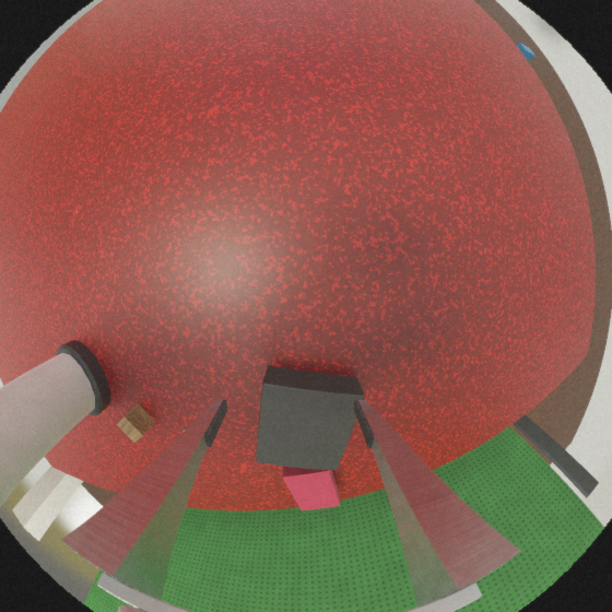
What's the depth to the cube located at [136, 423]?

0.162 meters

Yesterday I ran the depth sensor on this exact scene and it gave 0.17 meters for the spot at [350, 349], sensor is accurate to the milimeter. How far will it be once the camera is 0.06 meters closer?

0.11 meters

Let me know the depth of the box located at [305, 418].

0.151 meters

